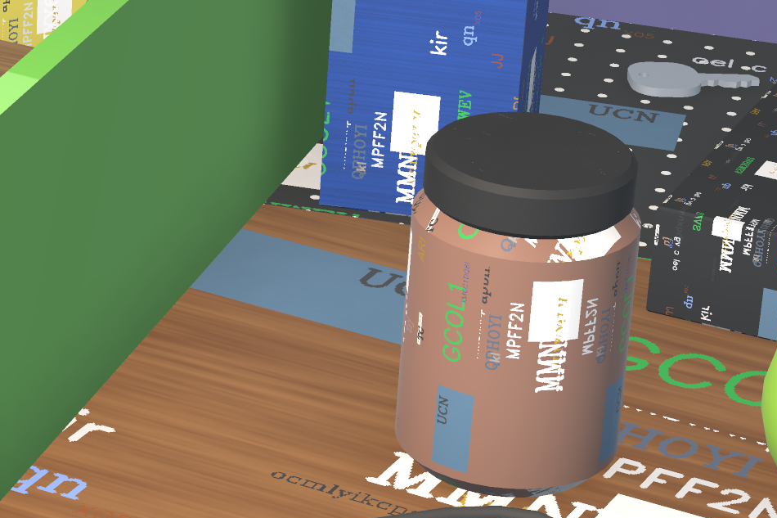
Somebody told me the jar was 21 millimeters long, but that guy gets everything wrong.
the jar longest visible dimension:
111 millimeters
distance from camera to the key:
1384 millimeters
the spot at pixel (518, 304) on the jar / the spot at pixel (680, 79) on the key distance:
348 millimeters
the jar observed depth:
1051 millimeters
